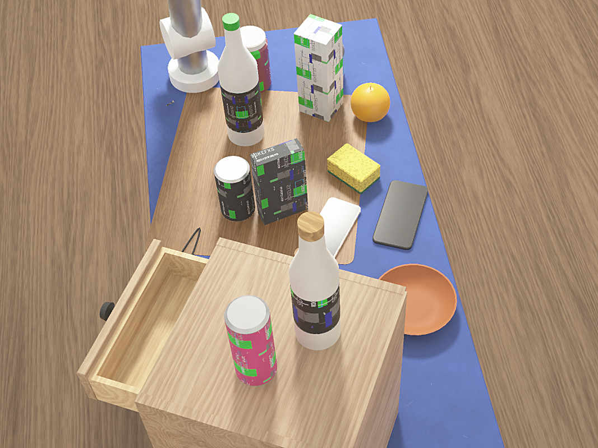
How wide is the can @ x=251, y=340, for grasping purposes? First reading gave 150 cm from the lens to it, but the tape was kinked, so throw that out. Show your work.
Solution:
Distance from the camera ≈ 109.1 cm
Edges: (230, 344), (273, 336)
Apparent size = √((273 − 230)² + (344 − 336)²) = 44 px
Focal length ≈ 930 px
Actual size = distance from the camera × apparent size / focal length = 109.1 × 44 / 930 = 5.2 cm
